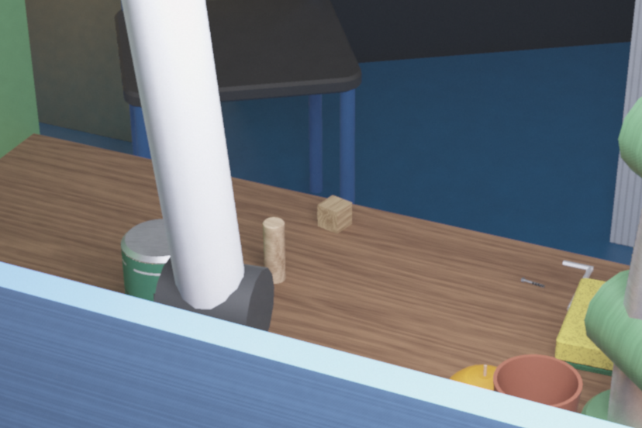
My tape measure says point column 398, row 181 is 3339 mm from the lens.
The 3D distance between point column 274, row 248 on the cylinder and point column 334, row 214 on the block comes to 117 mm.
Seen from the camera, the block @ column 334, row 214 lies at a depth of 1568 mm.
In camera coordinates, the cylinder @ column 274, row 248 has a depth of 1474 mm.
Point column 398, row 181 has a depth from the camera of 3339 mm.
